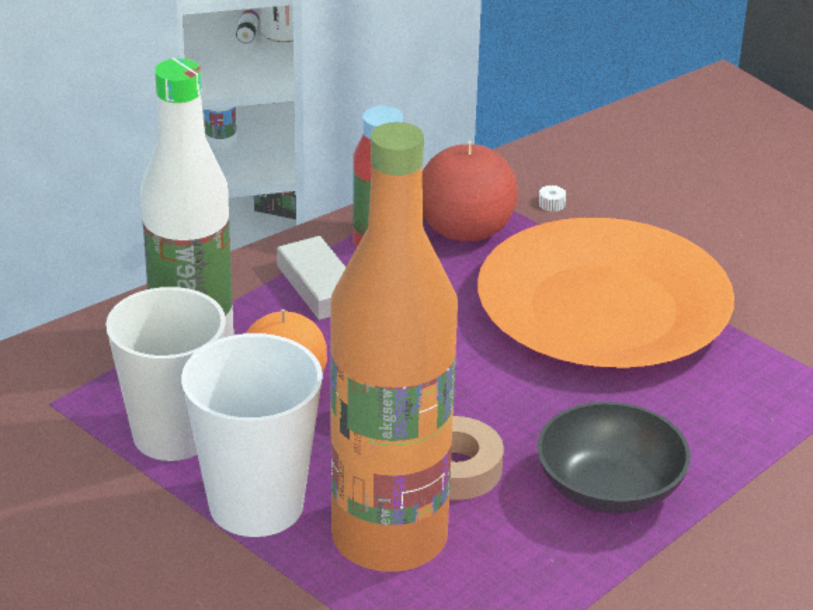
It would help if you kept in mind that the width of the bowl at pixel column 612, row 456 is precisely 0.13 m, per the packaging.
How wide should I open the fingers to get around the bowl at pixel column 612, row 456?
0.13 m.
